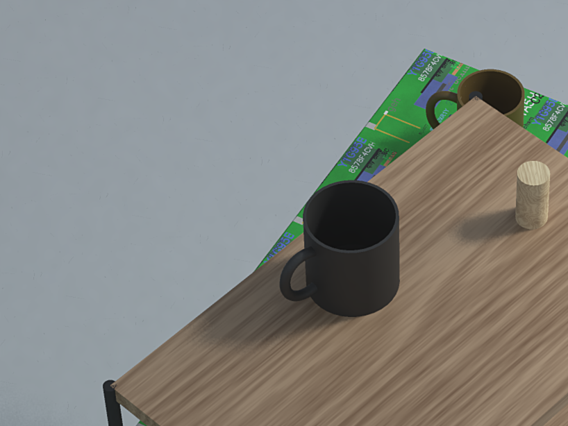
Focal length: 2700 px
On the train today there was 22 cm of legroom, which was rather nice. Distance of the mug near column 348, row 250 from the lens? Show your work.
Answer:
Physical size ≈ 9.5 cm
Edges: (303, 233), (399, 263)
Size in the image = √((399 - 303)² + (263 - 233)²) = 101 px
Depth = focal length · physical size / size in the image = 2700 · 9.5 / 101 = 254.0 cm
